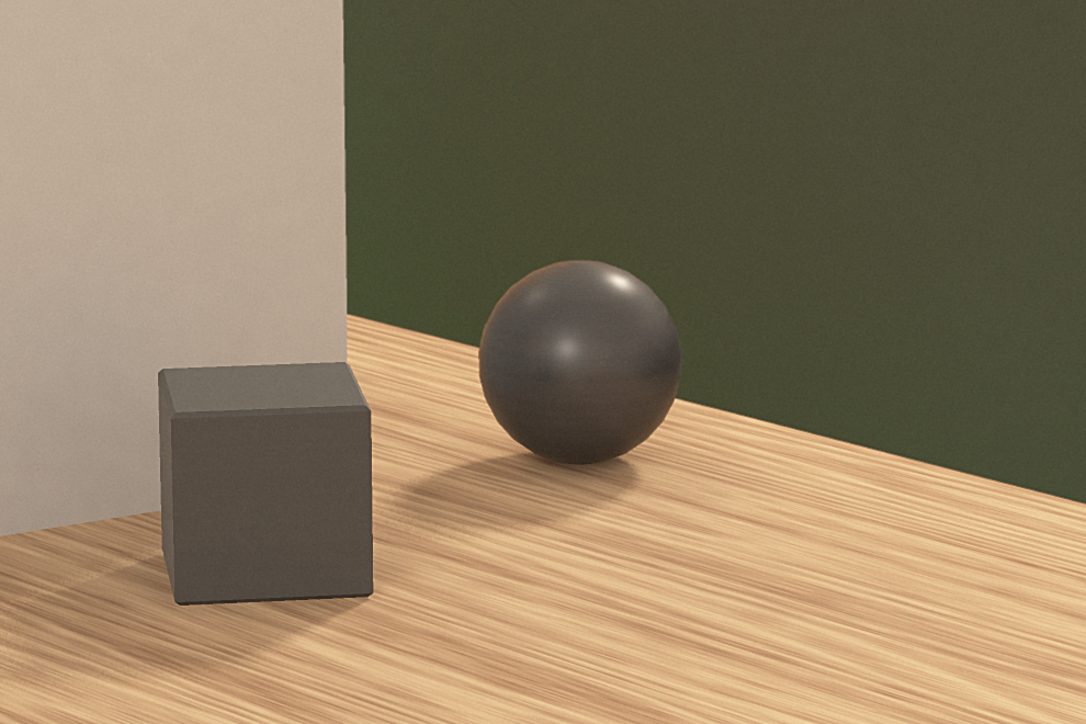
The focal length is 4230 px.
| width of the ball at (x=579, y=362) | 49 mm. |
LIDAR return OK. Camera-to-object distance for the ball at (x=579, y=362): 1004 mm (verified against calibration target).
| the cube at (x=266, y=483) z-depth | 910 mm. |
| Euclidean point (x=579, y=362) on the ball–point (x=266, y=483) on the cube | 119 mm. |
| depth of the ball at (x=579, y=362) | 1004 mm. |
